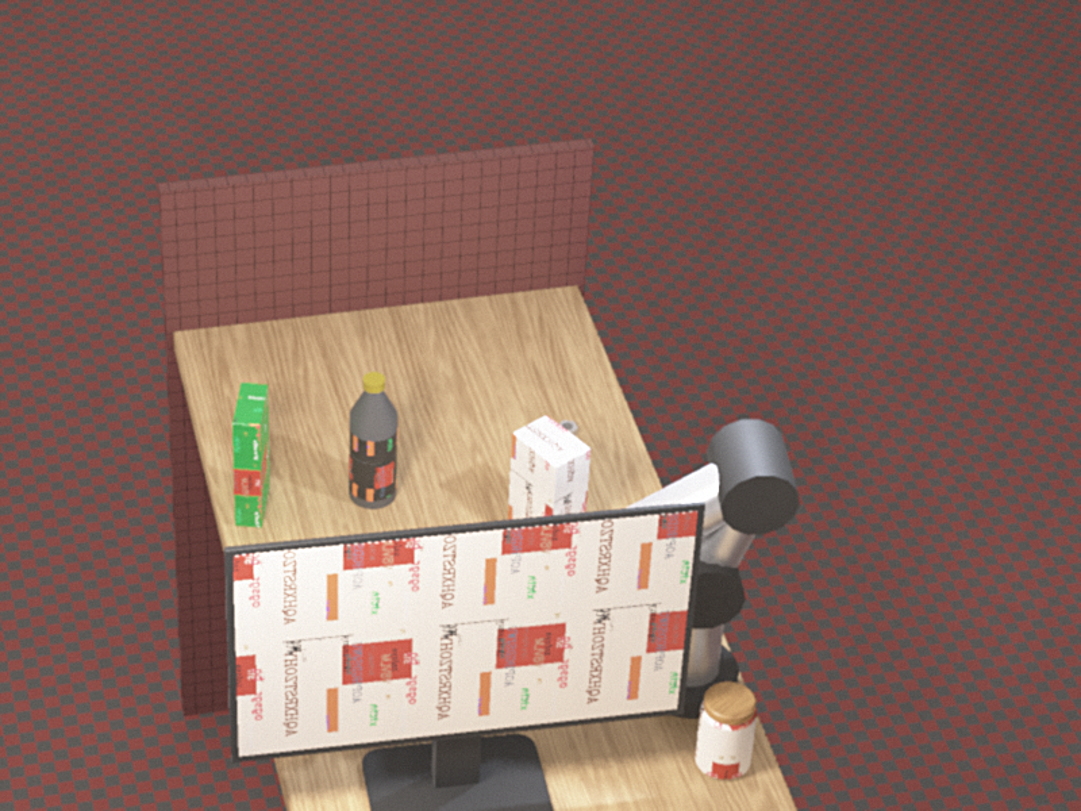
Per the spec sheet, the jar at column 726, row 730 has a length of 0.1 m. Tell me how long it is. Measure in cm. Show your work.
Actual size = 10.0 cm (given)
No estimate is needed, so the answer is 10.0 cm.
